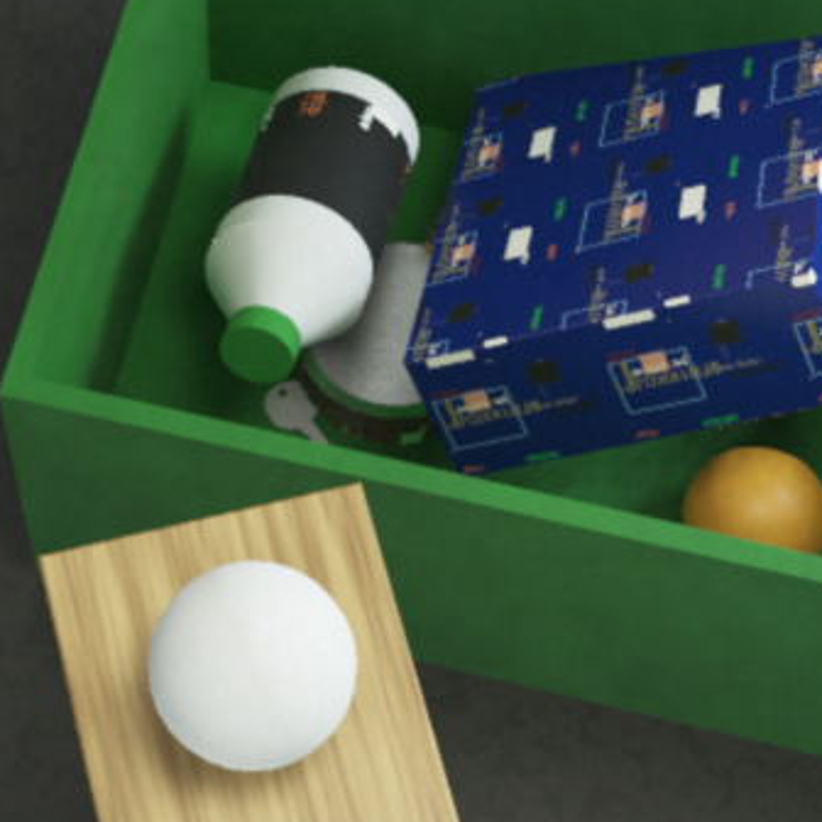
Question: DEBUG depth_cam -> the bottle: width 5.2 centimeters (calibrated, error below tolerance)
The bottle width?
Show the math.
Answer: True size = 5.2 cm (given)
Answer: 5.2 cm
